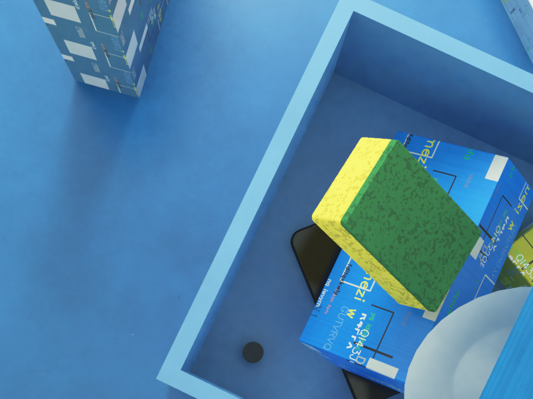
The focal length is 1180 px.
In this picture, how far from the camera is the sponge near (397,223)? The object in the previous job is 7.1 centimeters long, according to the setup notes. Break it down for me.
Actual span ~ 11.3 cm
Endpoints: (342, 167), (455, 277)
Span in pixels = sqrt((455 - 342)**2 + (277 - 167)**2) = 158 px
Distance = focal length * actual span / span in pixels = 1180 * 11.3 / 158 = 84.4 cm
